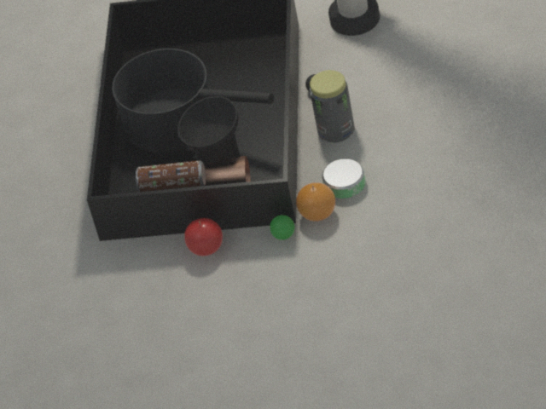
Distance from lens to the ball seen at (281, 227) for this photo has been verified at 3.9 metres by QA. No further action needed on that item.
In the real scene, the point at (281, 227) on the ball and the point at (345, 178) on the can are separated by 0.18 metres, point to point.
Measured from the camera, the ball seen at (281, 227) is 3.9 metres away.
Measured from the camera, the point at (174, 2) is 4.33 metres away.
